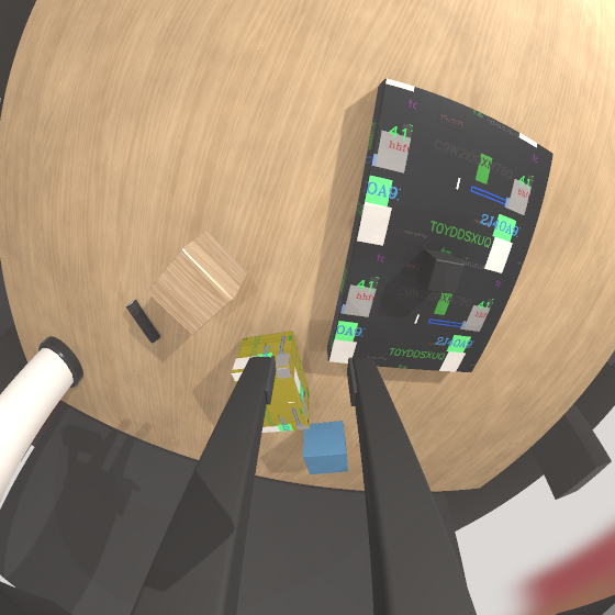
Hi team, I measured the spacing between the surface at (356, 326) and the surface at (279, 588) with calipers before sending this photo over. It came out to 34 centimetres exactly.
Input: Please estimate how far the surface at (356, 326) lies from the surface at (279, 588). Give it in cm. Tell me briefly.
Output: Based on your figure, 34 cm.
